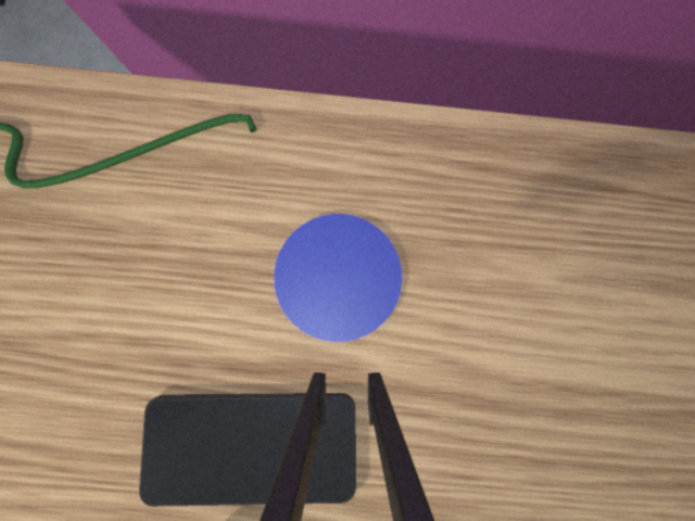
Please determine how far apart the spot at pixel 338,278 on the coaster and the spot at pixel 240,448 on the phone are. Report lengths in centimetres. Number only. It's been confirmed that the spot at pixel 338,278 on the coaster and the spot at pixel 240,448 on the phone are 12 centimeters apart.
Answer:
12
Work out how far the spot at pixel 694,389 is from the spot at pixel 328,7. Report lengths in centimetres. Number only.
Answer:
43.5
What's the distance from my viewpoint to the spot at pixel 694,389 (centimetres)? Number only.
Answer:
20.9
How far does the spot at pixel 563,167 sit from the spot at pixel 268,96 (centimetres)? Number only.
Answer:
21.7
